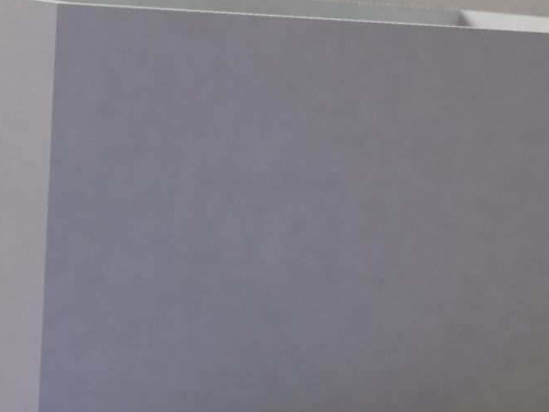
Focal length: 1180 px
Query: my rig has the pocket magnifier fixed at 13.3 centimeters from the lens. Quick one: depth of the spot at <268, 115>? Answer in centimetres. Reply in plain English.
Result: Depth: 23.4 cm.
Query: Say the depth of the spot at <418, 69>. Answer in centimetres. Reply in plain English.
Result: It's 25.6 cm away.
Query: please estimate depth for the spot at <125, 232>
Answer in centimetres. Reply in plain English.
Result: It's roughly 22 cm from the lens.
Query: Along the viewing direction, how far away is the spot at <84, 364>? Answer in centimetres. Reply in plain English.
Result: Close to 22 cm.
